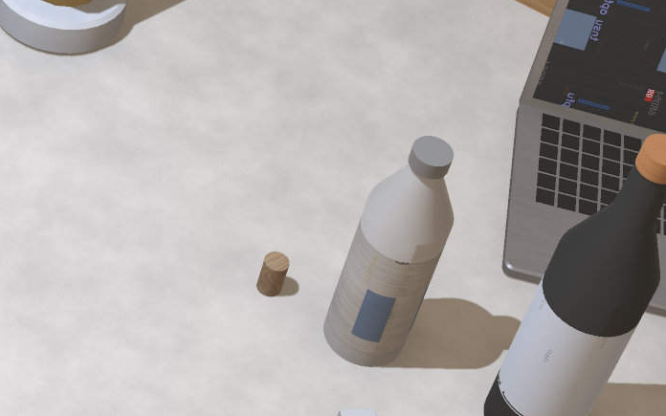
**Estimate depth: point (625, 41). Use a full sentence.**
The distance between the lens and point (625, 41) is 1.67m.

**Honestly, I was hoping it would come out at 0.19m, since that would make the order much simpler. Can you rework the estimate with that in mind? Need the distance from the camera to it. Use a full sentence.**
The range from the camera to point (625, 41) is 1.67m.

